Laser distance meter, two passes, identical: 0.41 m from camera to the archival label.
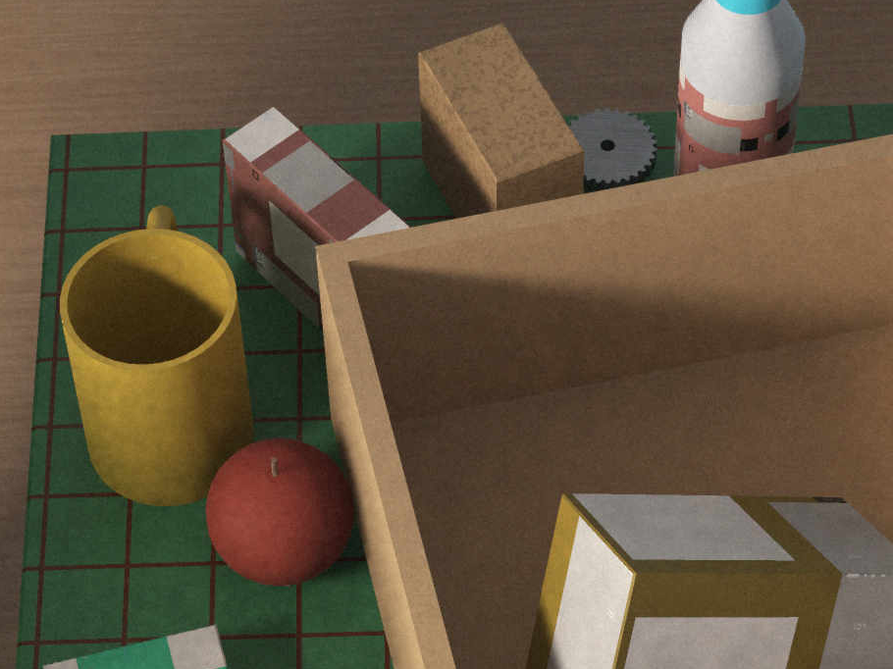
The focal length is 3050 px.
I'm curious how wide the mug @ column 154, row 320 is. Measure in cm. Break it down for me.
Depth ≈ 123.6 cm
Opposite edges: (72, 374), (242, 340)
Span in the image = √((242 − 72)² + (374 − 340)²) = 173 px
Real span = depth × span in the image ÷ focal length = 123.6 × 173 ÷ 3050 = 7.0 cm
